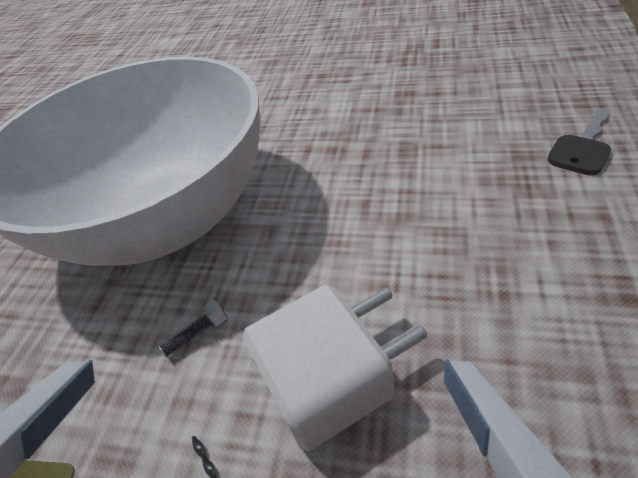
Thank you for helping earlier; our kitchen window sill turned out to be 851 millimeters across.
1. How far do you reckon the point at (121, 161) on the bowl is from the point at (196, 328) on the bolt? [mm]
Roughly 122 millimeters.
